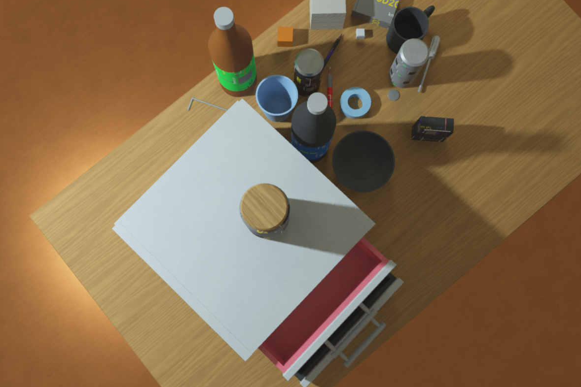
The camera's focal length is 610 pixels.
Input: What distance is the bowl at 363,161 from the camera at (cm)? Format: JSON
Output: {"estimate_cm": 121}
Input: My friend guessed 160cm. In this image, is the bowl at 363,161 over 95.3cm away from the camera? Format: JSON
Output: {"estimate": true}
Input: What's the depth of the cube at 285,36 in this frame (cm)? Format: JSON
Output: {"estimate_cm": 121.6}
